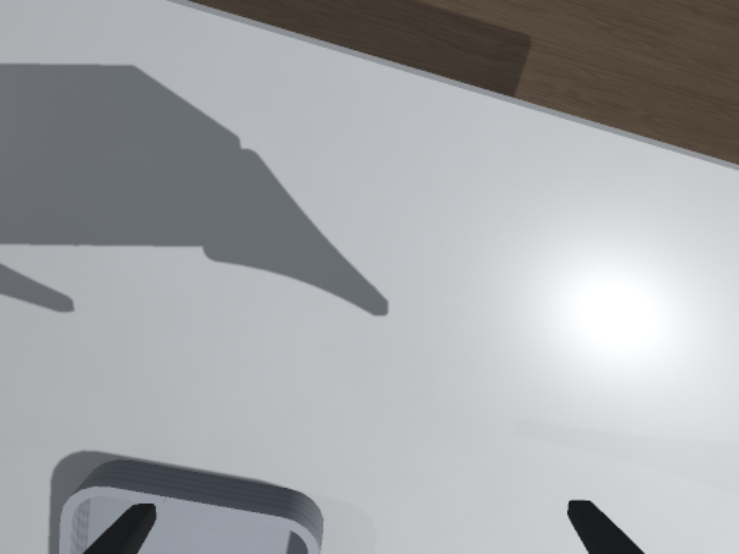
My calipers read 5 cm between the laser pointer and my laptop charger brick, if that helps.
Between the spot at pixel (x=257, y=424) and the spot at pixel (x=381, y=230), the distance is 8.7 cm.
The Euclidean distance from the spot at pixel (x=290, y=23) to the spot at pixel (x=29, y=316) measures 99 cm.
